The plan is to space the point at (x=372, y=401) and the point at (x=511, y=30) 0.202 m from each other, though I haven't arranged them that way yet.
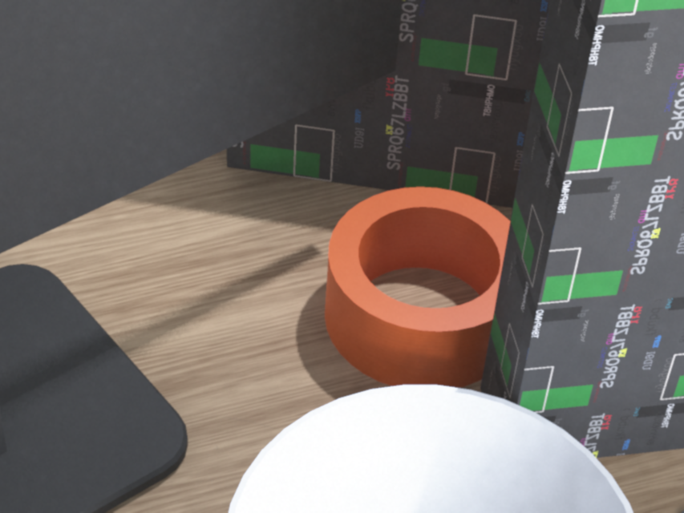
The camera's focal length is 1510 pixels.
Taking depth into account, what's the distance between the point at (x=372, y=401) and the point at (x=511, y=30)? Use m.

approx 0.222 m

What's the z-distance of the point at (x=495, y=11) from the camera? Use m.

Around 0.807 m.

